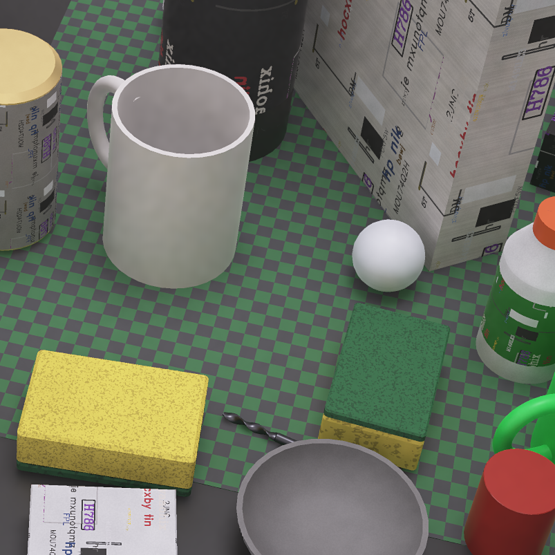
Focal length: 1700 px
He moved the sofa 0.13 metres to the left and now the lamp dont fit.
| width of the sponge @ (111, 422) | 0.066 metres. |
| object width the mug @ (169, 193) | 0.083 metres. |
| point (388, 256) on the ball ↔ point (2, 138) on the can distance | 0.233 metres. |
